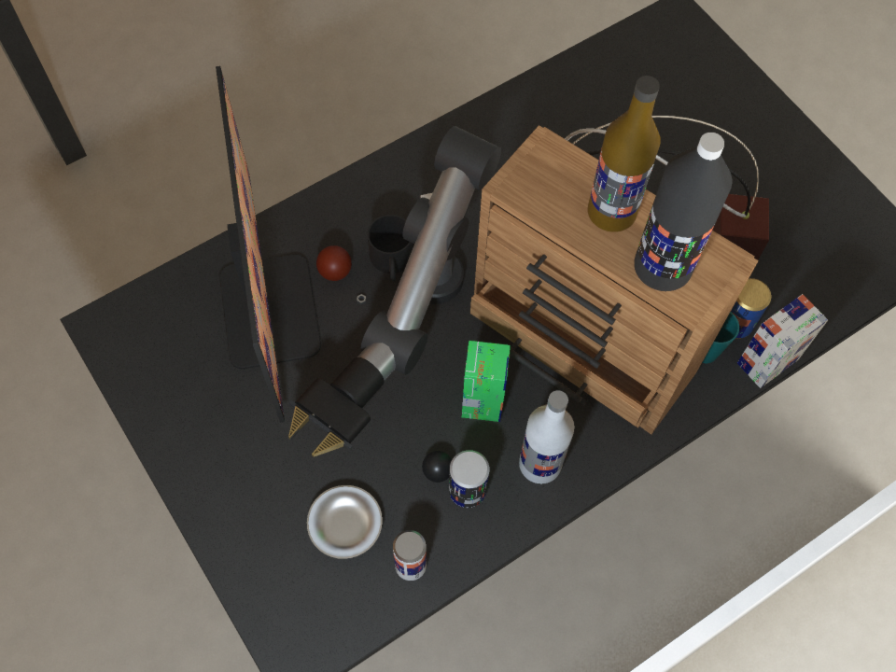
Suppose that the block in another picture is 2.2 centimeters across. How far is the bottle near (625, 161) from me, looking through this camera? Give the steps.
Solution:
Real size ≈ 7.1 cm
Edges: (603, 145), (653, 161)
Size in pixels = √((653 − 603)² + (161 − 145)²) = 52 px
Focal length ≈ 1080 px
Distance = focal length × real size ÷ size in pixels = 1080 × 7.1 ÷ 52 = 147.5 cm
